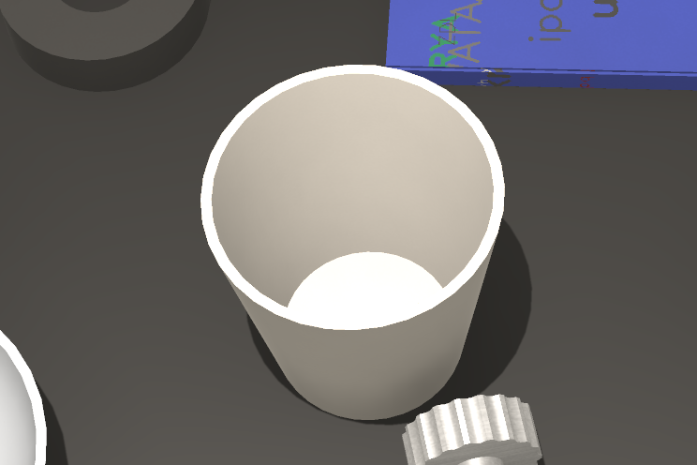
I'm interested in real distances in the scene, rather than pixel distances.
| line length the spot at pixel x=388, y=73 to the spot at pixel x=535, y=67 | 103 millimeters |
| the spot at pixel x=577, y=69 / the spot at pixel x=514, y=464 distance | 141 millimeters |
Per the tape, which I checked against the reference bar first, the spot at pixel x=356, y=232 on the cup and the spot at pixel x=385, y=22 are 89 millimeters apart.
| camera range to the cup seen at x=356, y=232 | 701 millimeters |
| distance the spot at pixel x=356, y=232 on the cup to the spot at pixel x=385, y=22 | 89 millimeters |
